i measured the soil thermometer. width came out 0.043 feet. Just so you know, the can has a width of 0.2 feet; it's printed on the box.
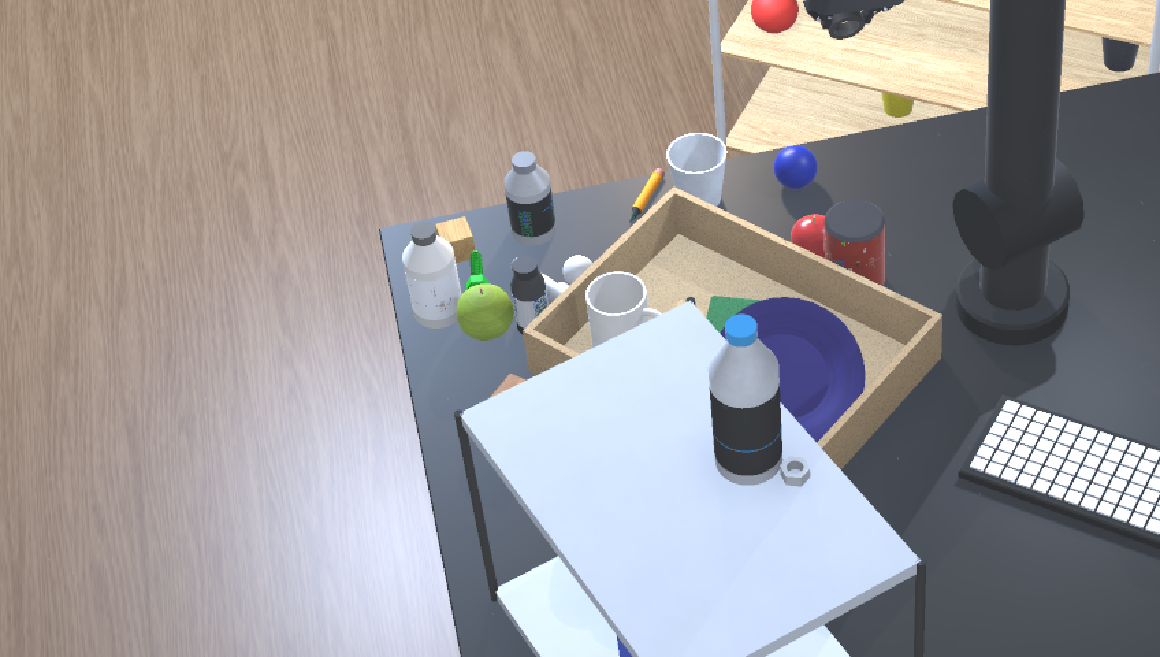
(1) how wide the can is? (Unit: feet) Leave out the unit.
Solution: 0.2
